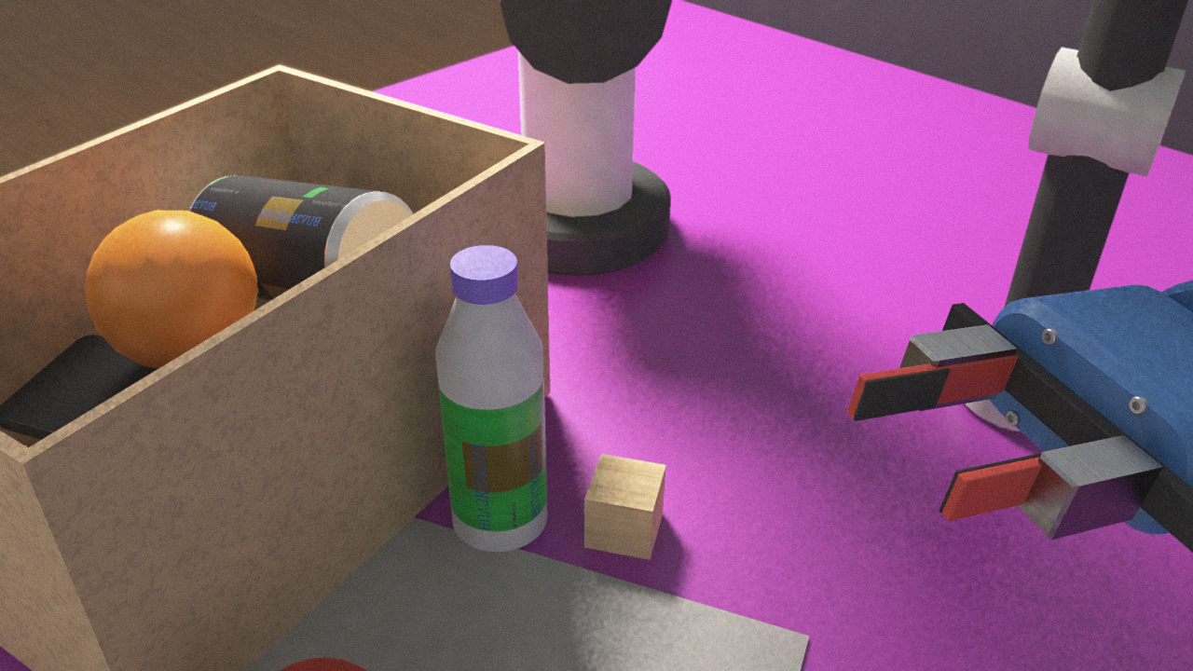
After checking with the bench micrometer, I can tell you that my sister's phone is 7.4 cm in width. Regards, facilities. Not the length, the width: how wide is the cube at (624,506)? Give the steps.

Depth ≈ 52.4 cm
Opposite edges: (585, 498), (661, 513)
Apparent span = √((661 − 585)² + (513 − 498)²) = 77 px
Focal length ≈ 1030 px
Real span = depth × apparent span ÷ focal length = 52.4 × 77 ÷ 1030 = 3.9 cm
